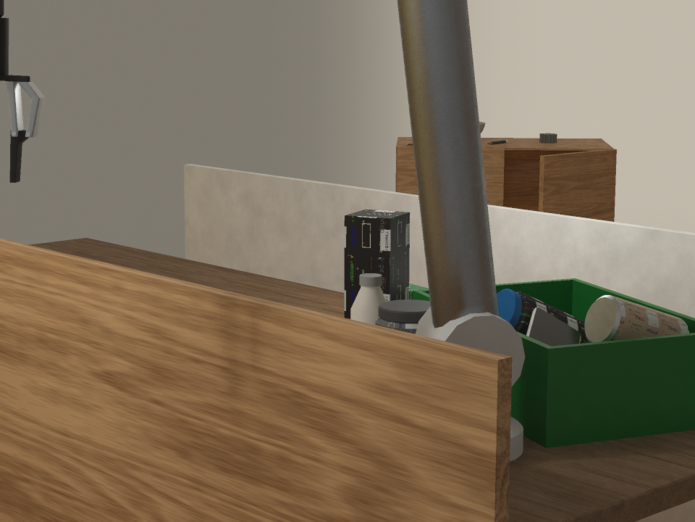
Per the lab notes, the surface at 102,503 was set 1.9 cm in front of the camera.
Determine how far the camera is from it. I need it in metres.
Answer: 1.9 cm can't be right. It looks like about 1.95 m.
